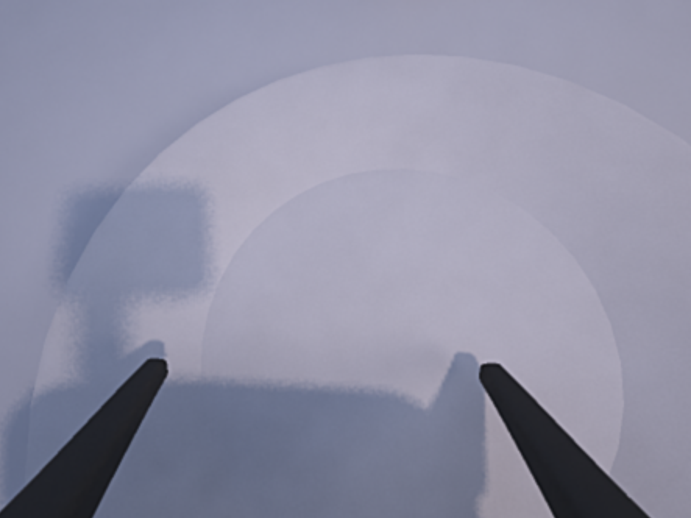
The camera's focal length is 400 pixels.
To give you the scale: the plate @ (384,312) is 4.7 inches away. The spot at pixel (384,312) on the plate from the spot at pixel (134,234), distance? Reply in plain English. I get 3.3 inches.
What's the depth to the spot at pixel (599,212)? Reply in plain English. The camera is 4.8 inches from the spot at pixel (599,212).
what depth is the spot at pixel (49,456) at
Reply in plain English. The depth is 3.9 inches.
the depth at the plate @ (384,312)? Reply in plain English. Using the given value, 4.7 inches.
